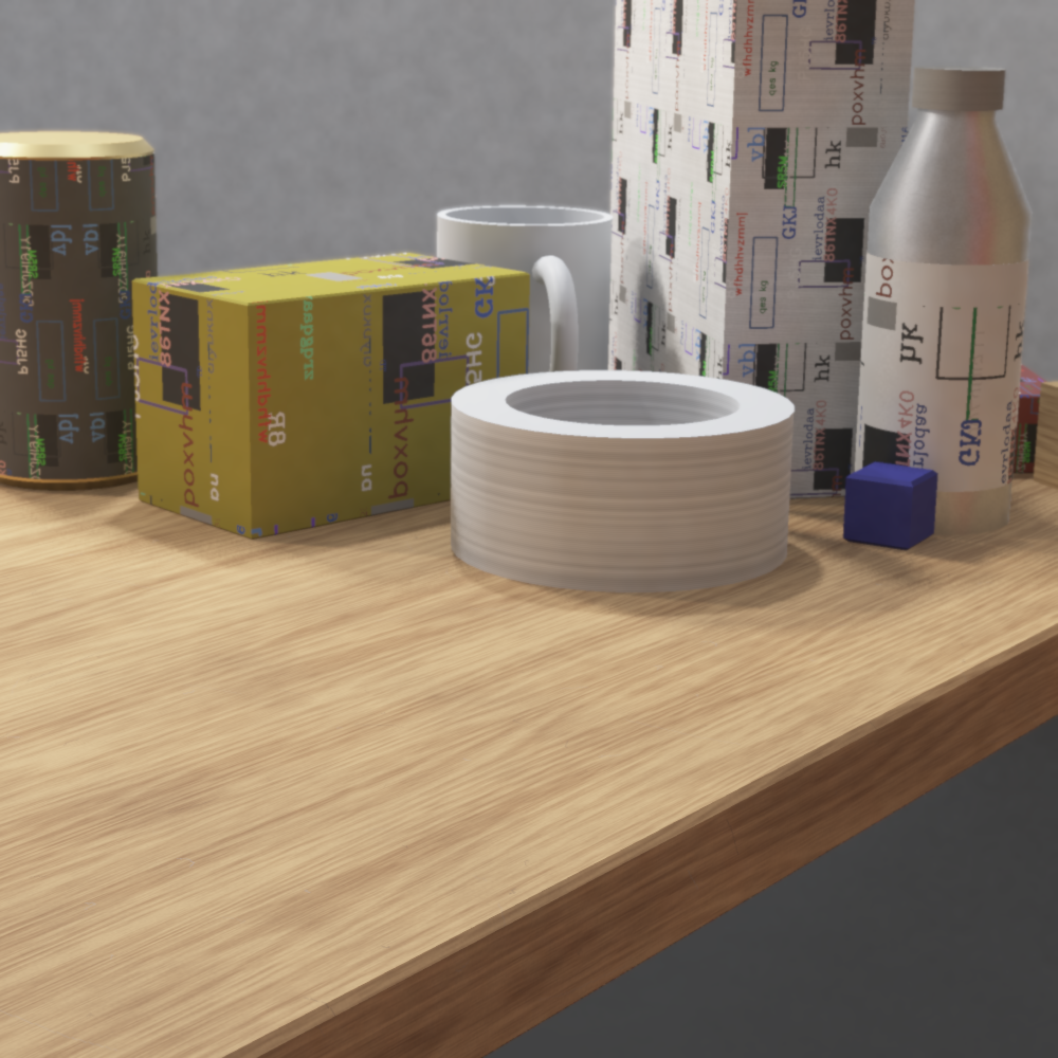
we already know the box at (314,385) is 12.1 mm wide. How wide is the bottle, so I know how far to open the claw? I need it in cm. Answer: About 5.3 centimeters.
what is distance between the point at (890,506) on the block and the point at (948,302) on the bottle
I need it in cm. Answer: About 7 centimeters.
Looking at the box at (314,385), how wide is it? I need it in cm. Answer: Roughly 12.1 centimeters. The 12.1 mm figure must have the wrong number or unit.
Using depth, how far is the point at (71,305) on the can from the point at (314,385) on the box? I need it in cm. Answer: About 10 centimeters.
